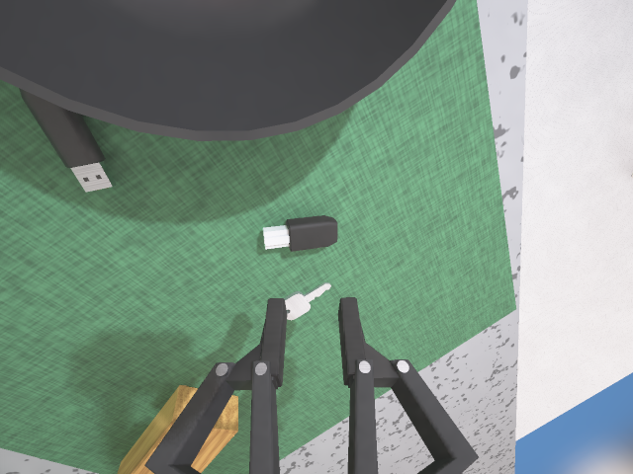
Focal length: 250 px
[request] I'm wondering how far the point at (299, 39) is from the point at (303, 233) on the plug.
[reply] 93 mm
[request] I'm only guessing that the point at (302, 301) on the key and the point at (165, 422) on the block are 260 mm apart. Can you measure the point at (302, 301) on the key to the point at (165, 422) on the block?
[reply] 129 mm
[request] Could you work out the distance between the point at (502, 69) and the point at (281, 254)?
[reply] 183 mm
